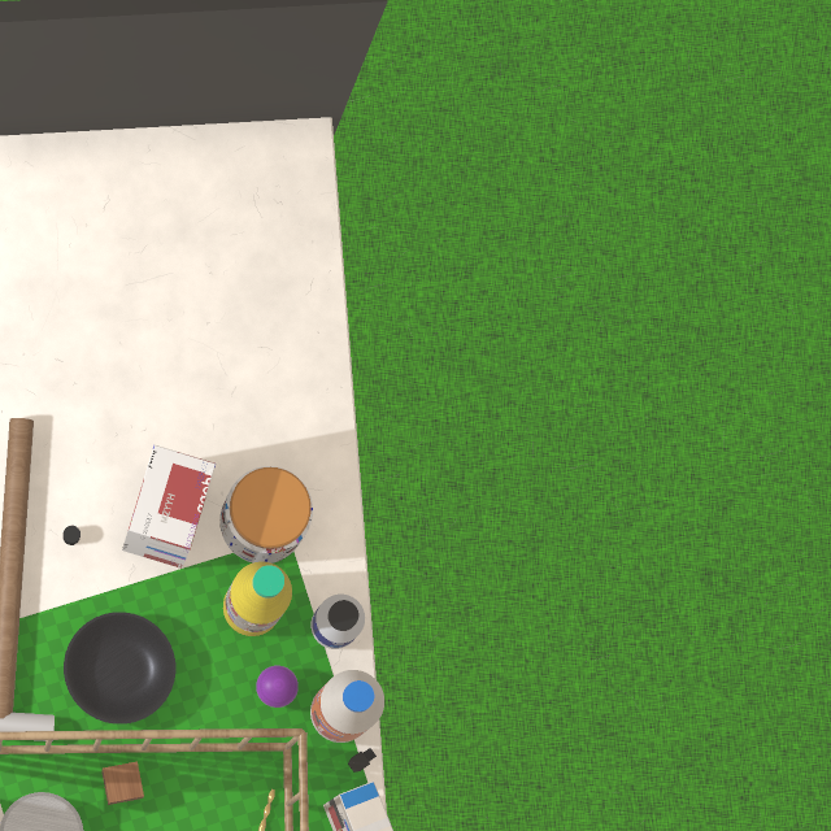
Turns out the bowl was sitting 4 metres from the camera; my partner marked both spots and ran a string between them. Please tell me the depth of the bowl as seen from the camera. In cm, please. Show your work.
Depth ≈ 400.0 cm, as given
Answer: 400.0 cm
